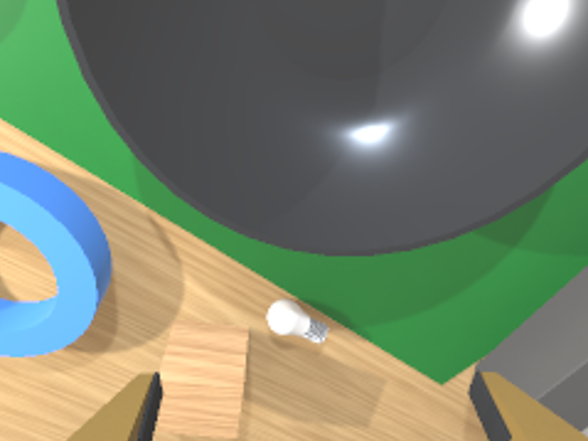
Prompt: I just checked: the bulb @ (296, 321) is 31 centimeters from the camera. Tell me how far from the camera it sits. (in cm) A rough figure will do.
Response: 31

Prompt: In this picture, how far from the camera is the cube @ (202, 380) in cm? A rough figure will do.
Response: 29

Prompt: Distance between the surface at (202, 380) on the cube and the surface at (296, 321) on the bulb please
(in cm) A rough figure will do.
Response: 7

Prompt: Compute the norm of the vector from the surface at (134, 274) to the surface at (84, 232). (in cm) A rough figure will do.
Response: 5

